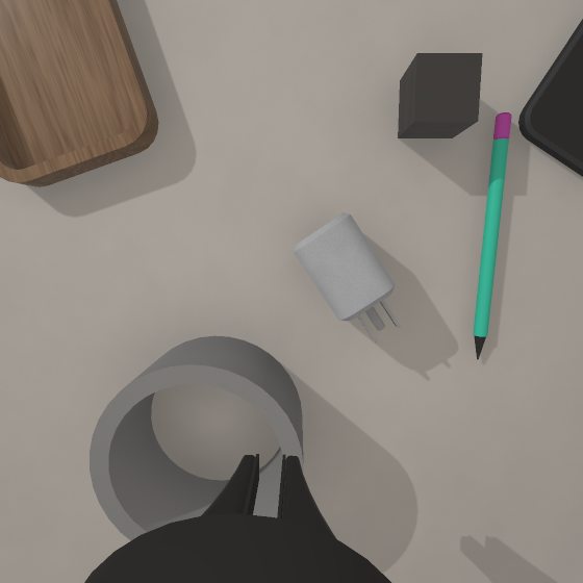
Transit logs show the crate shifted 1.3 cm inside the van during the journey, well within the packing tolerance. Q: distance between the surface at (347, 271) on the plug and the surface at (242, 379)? 6.4 cm
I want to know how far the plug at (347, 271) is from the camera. 16.6 cm
